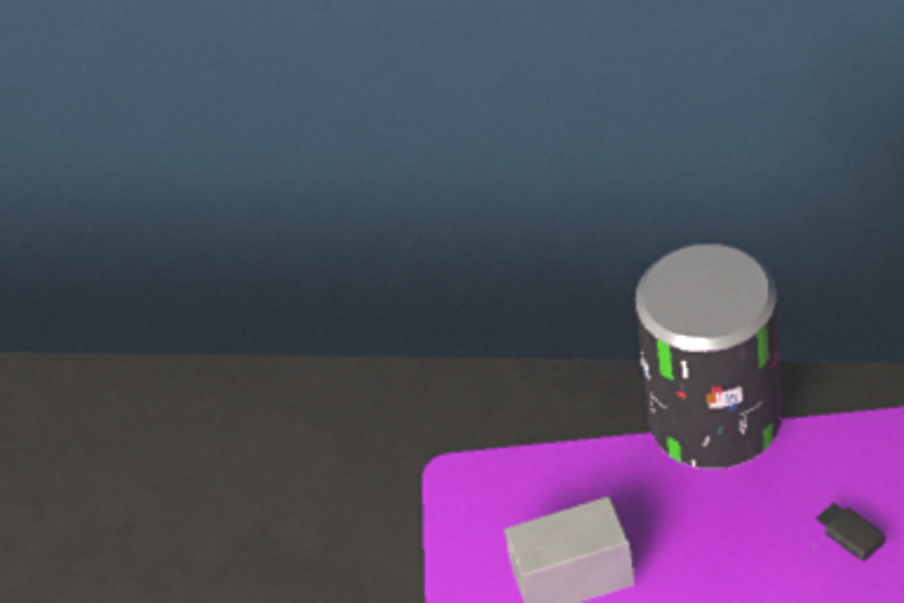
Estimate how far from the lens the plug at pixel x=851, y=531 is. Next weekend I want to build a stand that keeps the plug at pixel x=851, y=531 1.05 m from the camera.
1.42 m
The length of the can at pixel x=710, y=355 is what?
0.12 m
